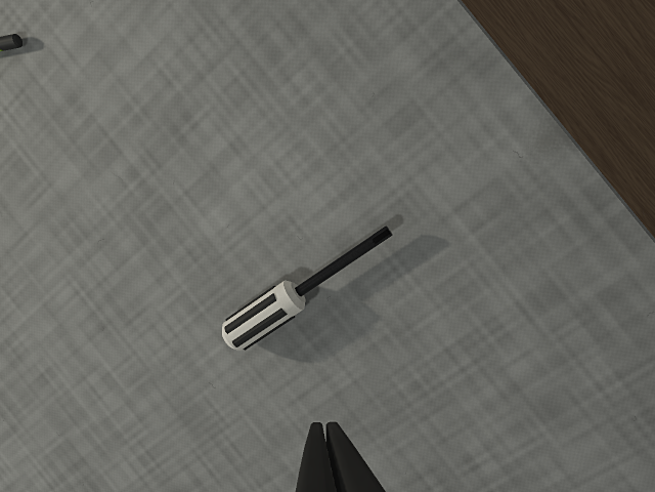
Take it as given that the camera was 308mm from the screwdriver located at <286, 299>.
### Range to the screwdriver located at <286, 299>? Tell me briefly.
308mm, as you mentioned.

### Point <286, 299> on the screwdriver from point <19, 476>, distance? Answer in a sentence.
I get 305mm.

